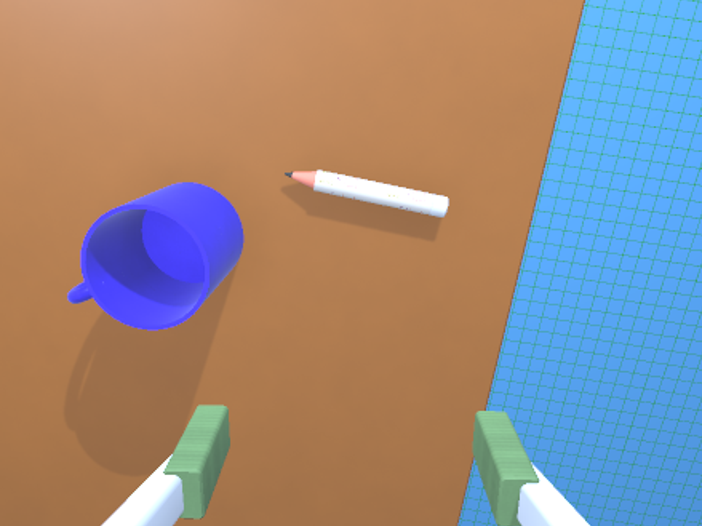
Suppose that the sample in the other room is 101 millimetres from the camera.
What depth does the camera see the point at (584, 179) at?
1145 millimetres
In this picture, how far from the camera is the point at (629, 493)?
1348 millimetres
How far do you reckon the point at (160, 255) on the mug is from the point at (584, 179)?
959 millimetres
